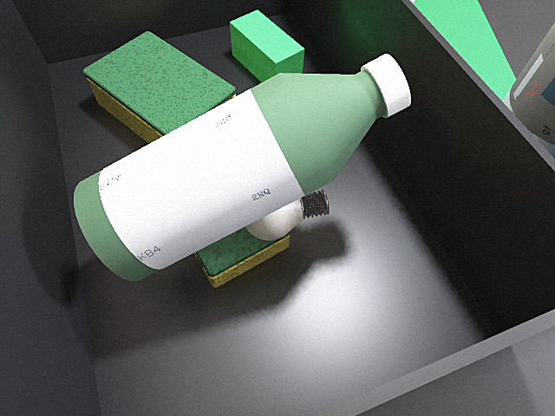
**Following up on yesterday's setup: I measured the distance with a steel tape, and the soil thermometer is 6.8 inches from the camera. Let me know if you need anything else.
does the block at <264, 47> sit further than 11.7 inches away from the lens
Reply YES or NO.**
YES

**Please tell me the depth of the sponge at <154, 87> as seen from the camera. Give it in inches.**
12.8

